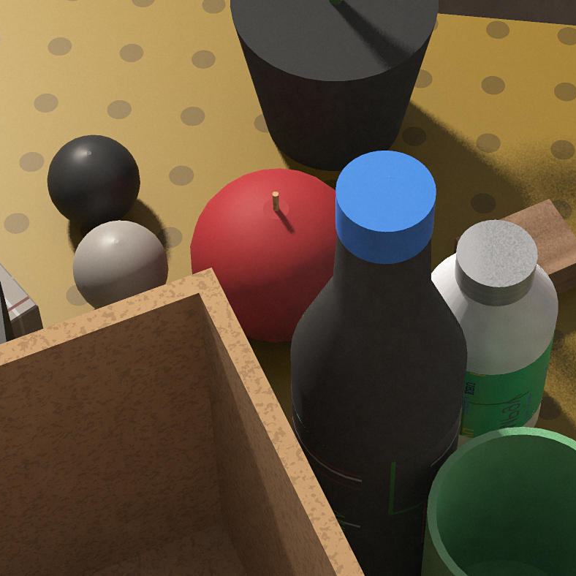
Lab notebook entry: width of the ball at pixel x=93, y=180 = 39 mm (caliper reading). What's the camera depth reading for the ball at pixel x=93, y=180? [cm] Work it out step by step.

Real size ≈ 3.9 cm (as stated)
Opposite edges: (49, 193), (138, 166)
Size in the image = √((138 - 49)² + (193 - 166)²) = 93 px
Focal length ≈ 1940 px
Depth = focal length · real size / size in the image = 1940 · 3.9 / 93 = 81.4 cm
